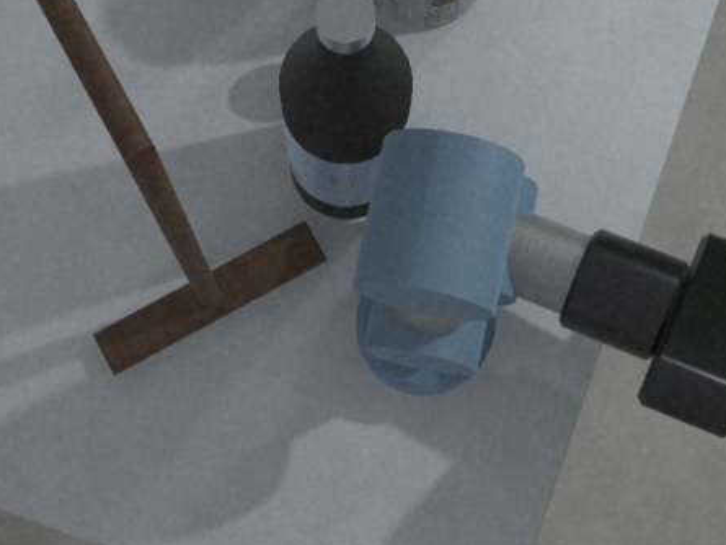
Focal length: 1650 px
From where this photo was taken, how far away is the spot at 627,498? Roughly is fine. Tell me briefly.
The spot at 627,498 is at a depth of 1.76 meters.
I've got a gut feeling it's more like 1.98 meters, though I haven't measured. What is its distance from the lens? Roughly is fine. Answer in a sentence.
The range from the camera to the spot at 627,498 is 1.76 meters.
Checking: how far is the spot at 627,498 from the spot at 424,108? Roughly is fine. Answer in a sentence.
The direct distance between the spot at 627,498 and the spot at 424,108 works out to 0.76 meters.
